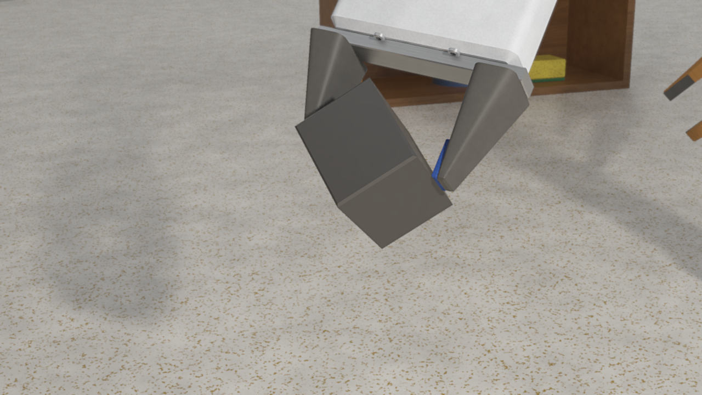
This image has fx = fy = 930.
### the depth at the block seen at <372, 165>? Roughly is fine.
34 cm

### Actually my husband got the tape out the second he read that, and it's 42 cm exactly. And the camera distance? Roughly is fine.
42 cm

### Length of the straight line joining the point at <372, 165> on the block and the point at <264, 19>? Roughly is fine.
330 cm

